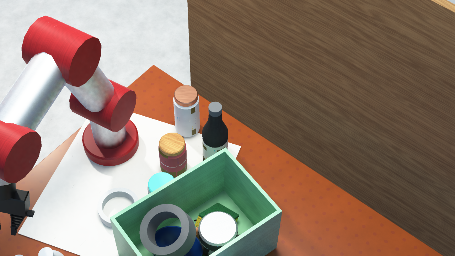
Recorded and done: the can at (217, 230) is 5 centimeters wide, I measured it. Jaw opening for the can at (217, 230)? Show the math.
Actual size ~ 5.0 cm (given)
There's nothing to calculate: the width is 5.0 cm.
